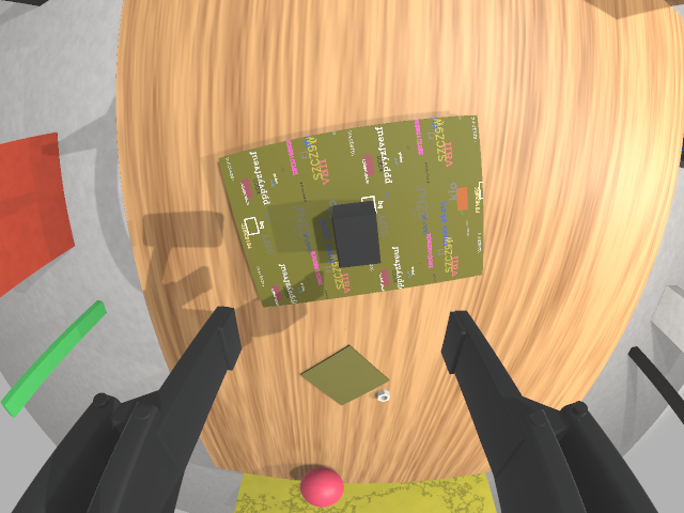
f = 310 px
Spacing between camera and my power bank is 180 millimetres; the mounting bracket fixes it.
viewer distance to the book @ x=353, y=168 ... 207 millimetres
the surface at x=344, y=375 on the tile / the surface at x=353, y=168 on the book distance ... 209 millimetres
